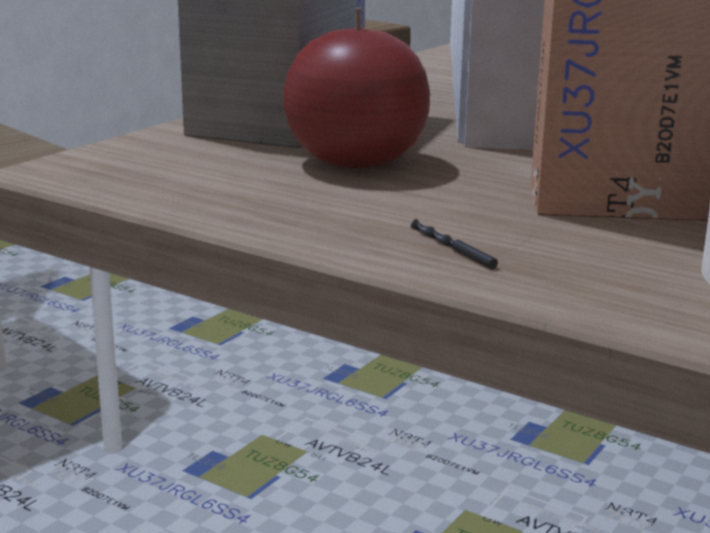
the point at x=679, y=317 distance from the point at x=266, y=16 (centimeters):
28
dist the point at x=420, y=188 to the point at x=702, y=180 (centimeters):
13
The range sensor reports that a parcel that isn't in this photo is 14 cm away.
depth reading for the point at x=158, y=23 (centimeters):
317
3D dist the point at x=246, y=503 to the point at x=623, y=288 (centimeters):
125
